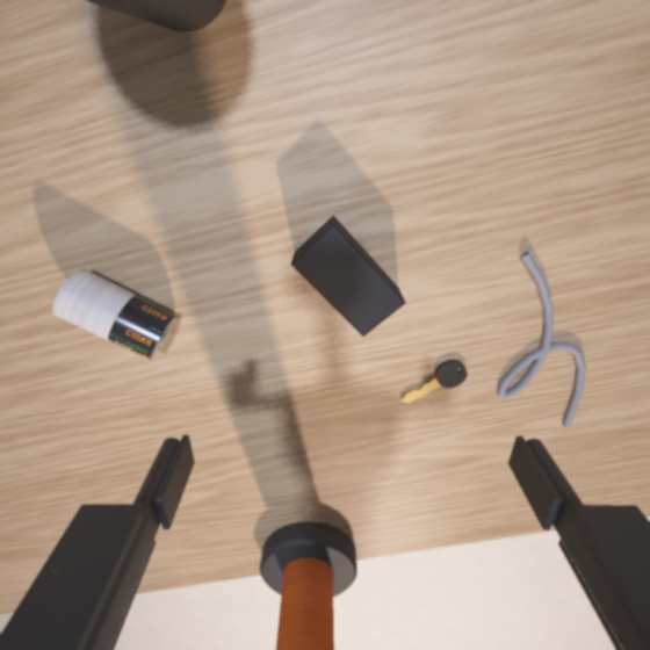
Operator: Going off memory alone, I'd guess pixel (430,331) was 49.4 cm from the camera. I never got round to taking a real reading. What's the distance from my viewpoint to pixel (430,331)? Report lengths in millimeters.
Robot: 270 millimetres
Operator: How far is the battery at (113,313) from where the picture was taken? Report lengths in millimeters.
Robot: 232 millimetres
